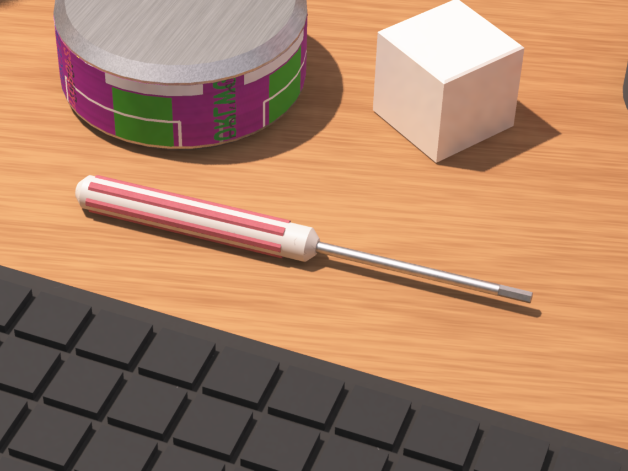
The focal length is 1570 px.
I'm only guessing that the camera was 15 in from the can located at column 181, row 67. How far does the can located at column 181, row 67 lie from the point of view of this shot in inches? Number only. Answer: 19.6
